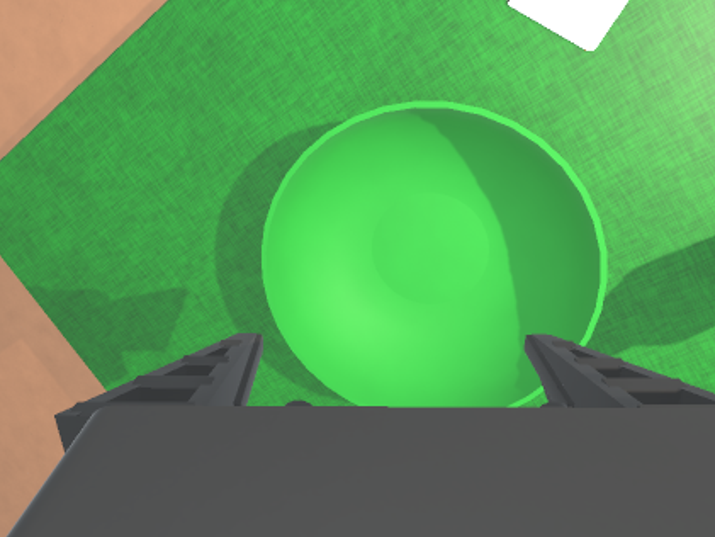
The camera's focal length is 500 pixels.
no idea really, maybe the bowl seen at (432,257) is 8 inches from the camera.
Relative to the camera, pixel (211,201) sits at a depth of 13 inches.
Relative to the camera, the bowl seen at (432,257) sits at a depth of 13 inches.
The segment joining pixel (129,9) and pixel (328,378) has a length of 41 inches.
